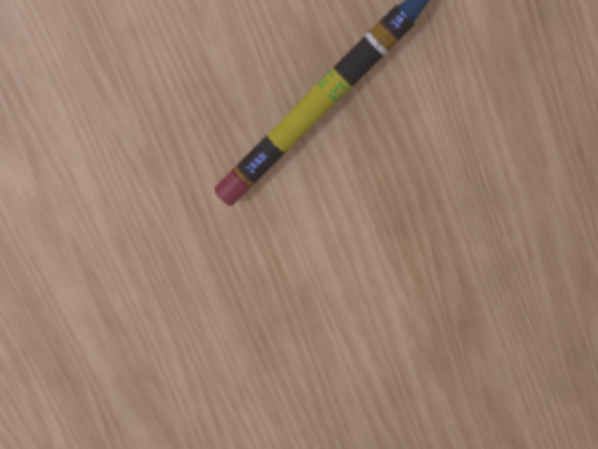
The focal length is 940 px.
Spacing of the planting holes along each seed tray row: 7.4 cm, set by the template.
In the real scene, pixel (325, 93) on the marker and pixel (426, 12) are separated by 5.9 cm, point to point.
